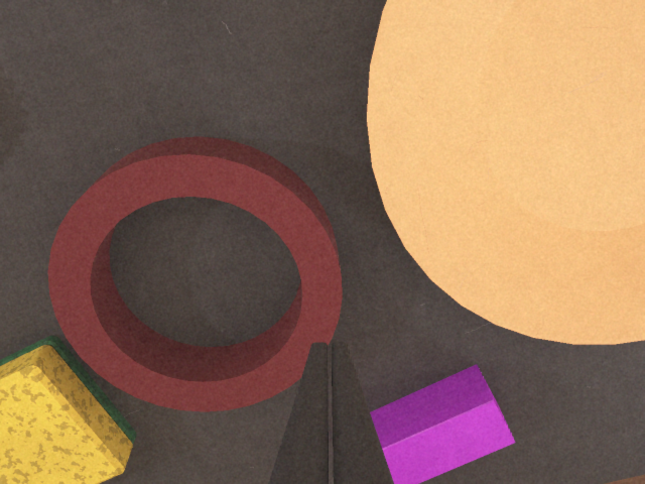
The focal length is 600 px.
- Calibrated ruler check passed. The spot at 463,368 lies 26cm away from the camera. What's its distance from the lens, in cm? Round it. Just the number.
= 26
